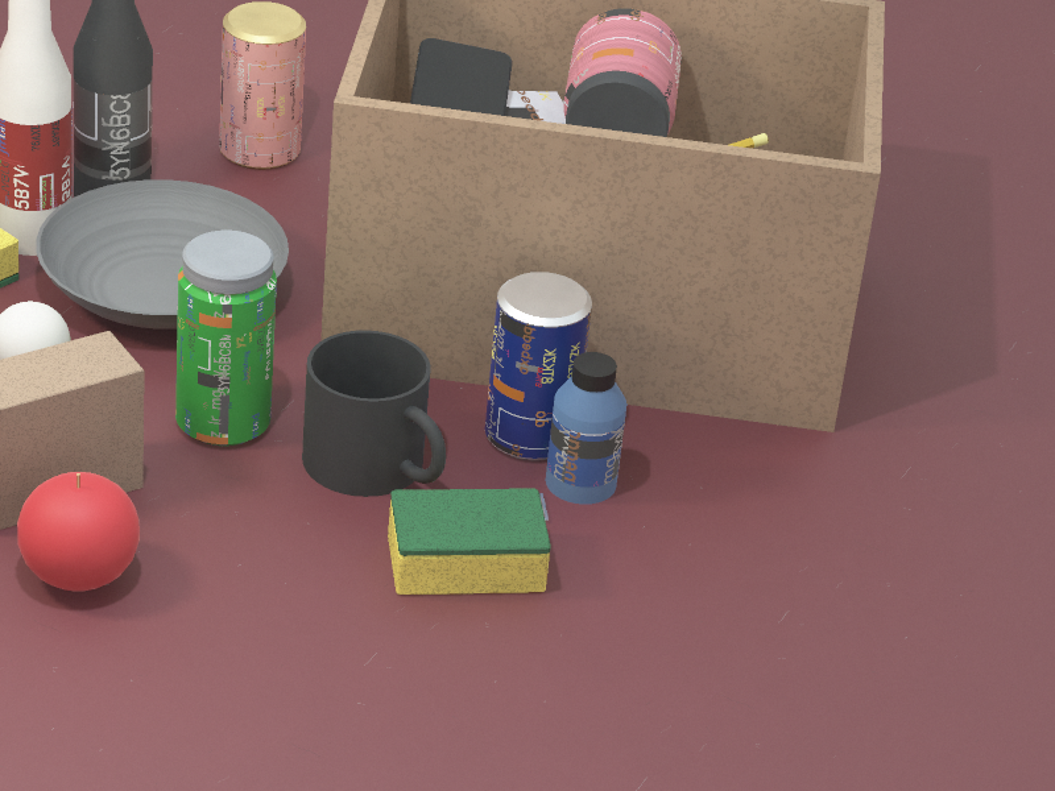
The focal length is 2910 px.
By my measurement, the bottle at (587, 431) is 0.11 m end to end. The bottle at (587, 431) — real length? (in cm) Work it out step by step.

Actual size ≈ 11.0 cm (from the question)
There's nothing to calculate: the length is 11.0 cm.
